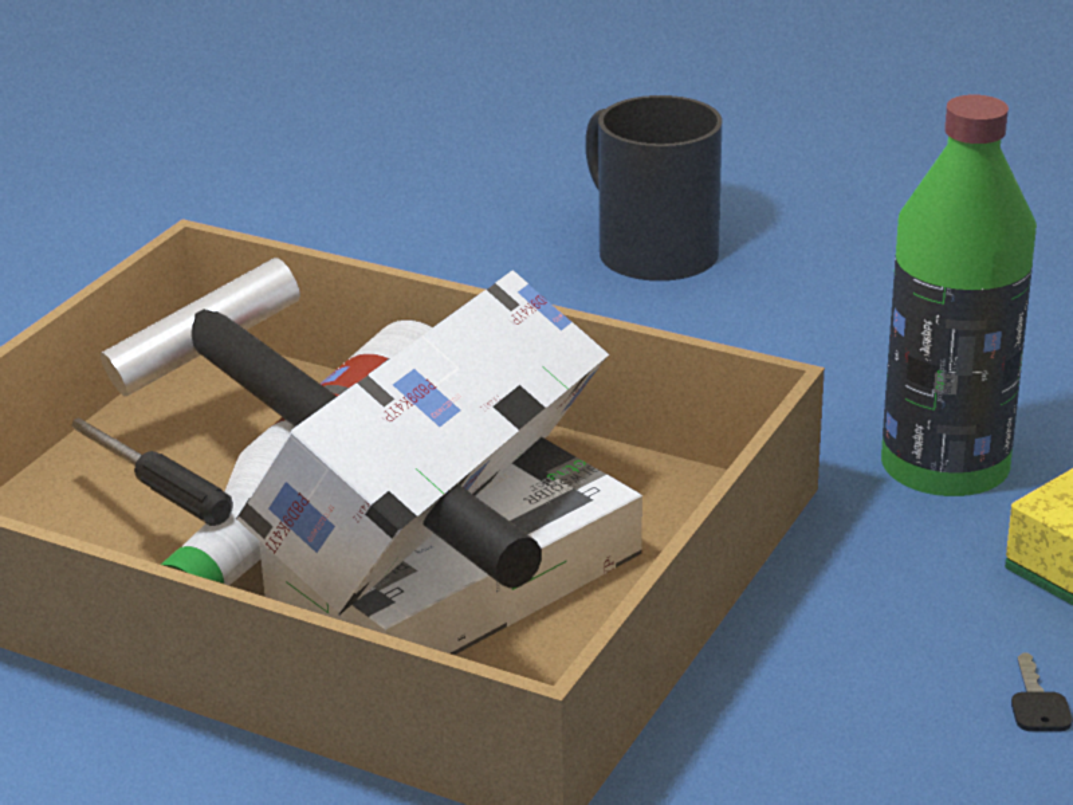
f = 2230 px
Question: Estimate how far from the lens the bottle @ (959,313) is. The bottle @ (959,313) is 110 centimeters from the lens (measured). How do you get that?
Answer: Depth = 110.0 cm (given)
No estimate is needed, so the answer is 110.0 cm.
